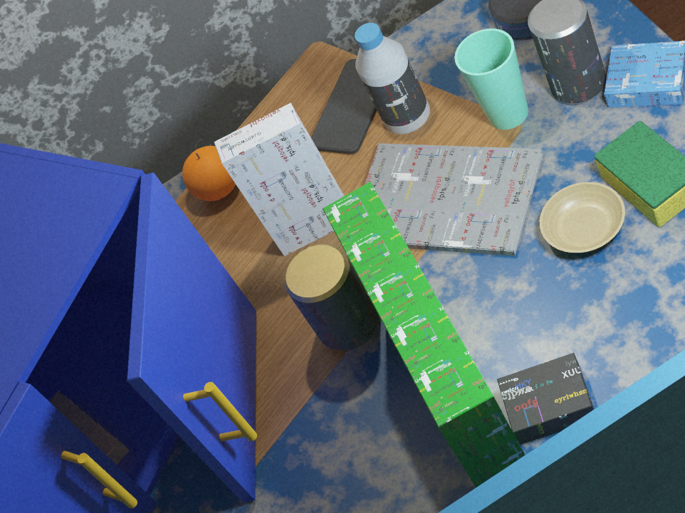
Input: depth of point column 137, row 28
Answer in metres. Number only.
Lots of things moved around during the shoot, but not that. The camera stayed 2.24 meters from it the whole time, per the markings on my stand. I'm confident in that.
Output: 2.24
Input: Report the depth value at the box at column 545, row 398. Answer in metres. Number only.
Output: 1.55
